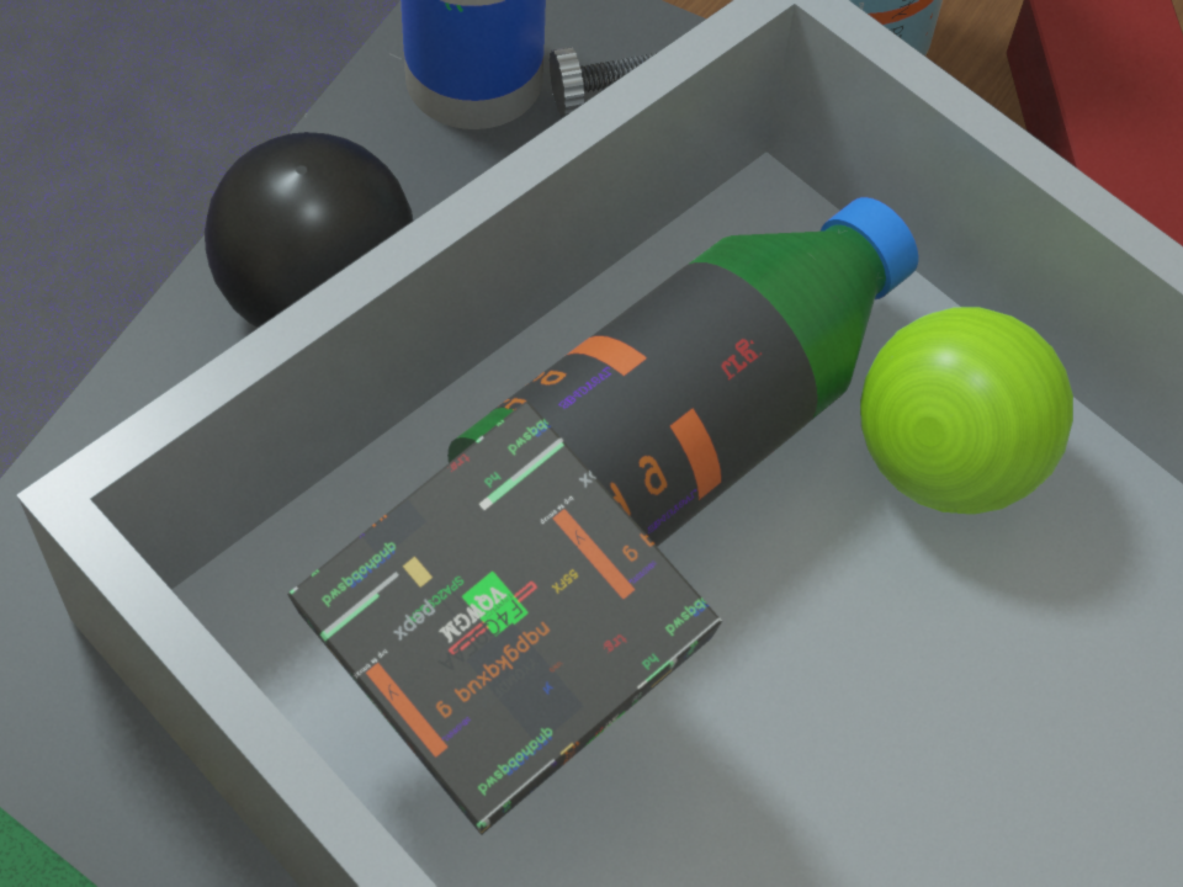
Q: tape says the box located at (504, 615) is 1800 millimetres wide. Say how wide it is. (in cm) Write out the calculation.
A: 1800 millimetres can't be right, so I'll go by the picture.
Depth ≈ 48.0 cm
Opposite edges: (383, 715), (626, 513)
Apparent span = √((626 - 383)² + (715 - 513)²) = 316 px
Focal length ≈ 1890 px
Physical span = depth · apparent span / focal length = 48.0 · 316 / 1890 = 8.0 cm
